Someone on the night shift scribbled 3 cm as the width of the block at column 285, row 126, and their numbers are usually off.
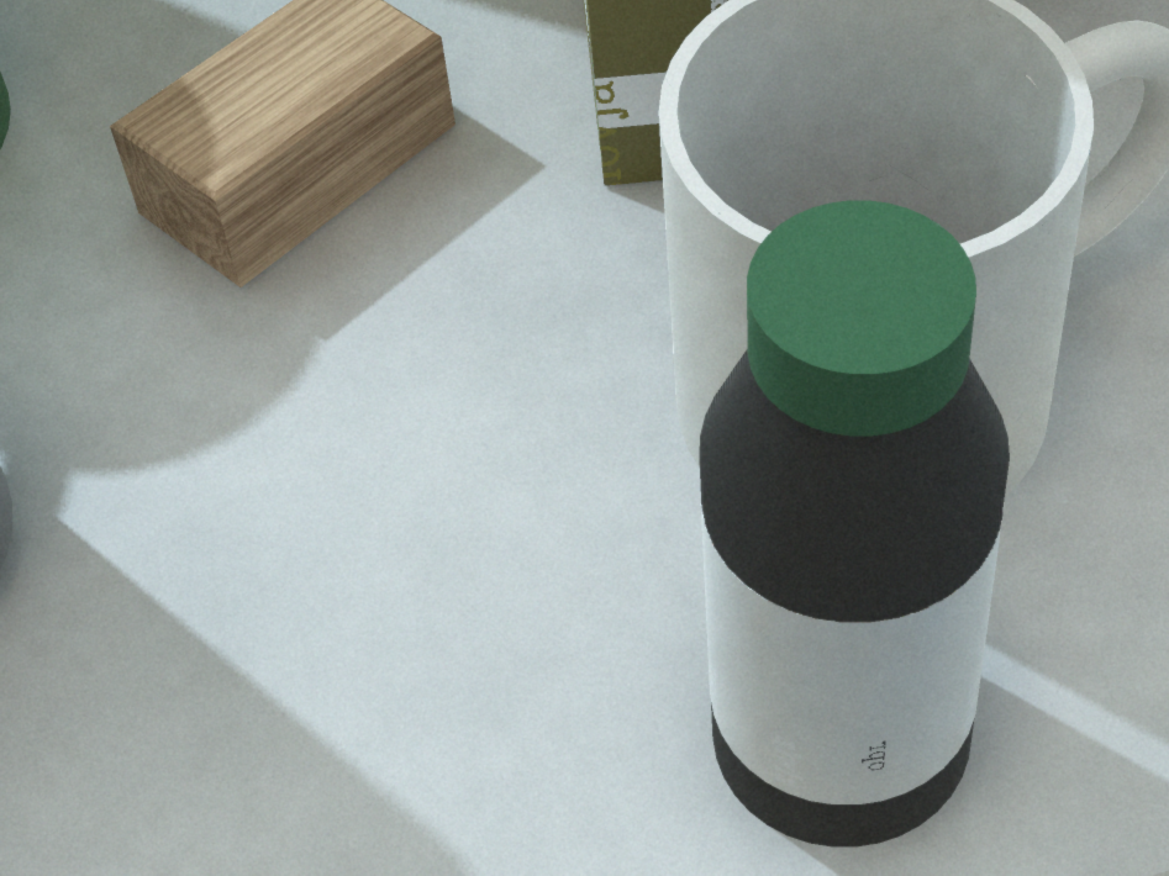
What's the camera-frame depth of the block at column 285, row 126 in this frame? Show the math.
True size ≈ 4.0 cm
Edges: (229, 45), (350, 204)
Apparent size = sqrt((350 - 229)^2 + (204 - 45)^2) = 200 px
Focal length ≈ 2210 px
Distance = focal length * true size / apparent size = 2210 * 4.0 / 200 = 44.2 cm
